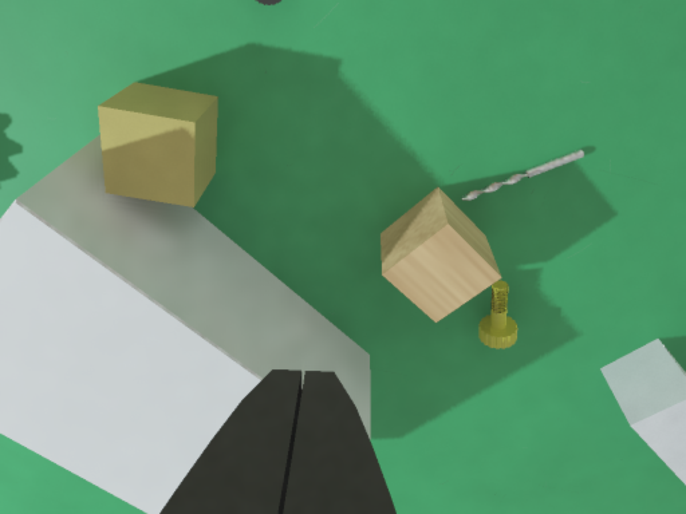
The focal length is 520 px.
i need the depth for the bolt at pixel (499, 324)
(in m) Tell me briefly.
The camera depth at the bolt at pixel (499, 324) is 0.266m.
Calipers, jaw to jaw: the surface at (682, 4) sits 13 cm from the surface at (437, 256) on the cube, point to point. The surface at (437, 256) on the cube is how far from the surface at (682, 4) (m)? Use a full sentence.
The direct distance between the surface at (437, 256) on the cube and the surface at (682, 4) works out to 0.13m.
